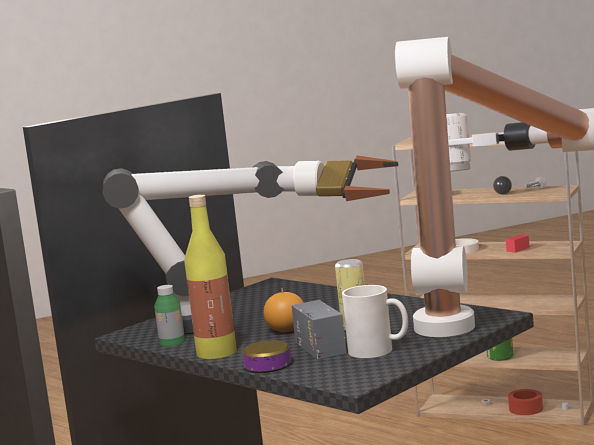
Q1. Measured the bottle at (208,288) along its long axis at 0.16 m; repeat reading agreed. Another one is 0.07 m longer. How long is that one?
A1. 0.23 m.

